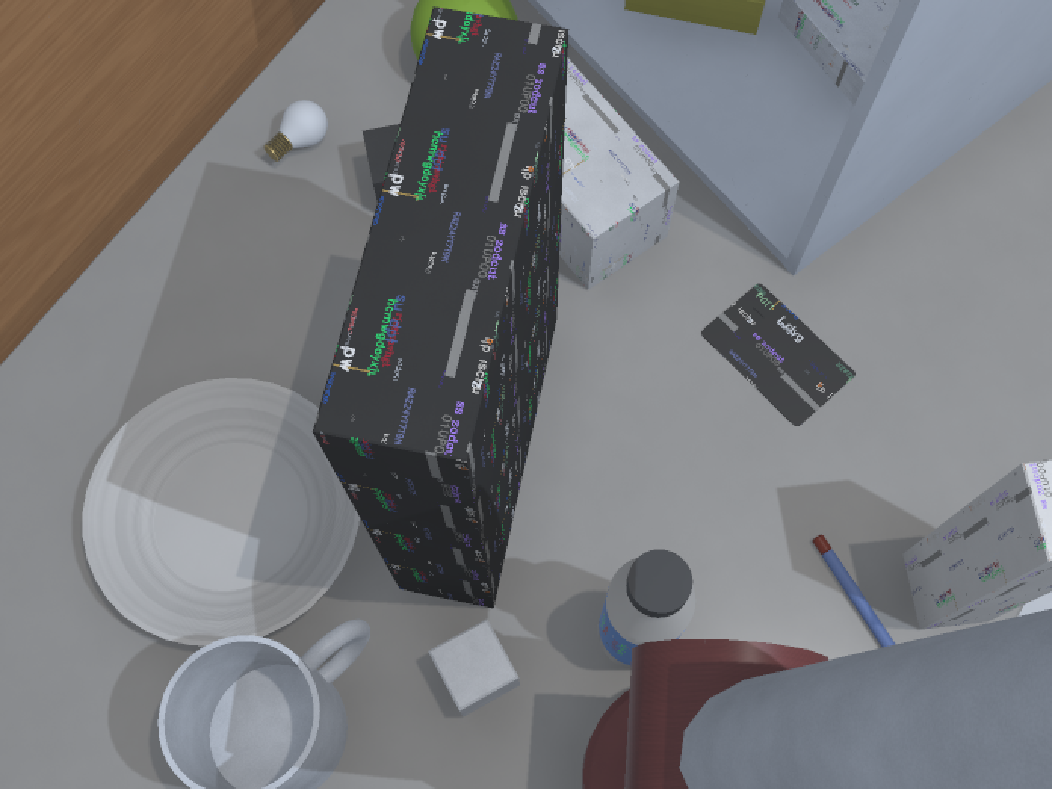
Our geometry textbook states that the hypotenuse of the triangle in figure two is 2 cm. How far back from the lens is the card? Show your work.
Physical size ≈ 8.6 cm
Opposite edges: (730, 305), (826, 401)
Size in pixels = √((826 − 730)² + (401 − 305)²) = 136 px
Focal length ≈ 1140 px
Depth = focal length × physical size ÷ size in pixels = 1140 × 8.6 ÷ 136 = 72.1 cm
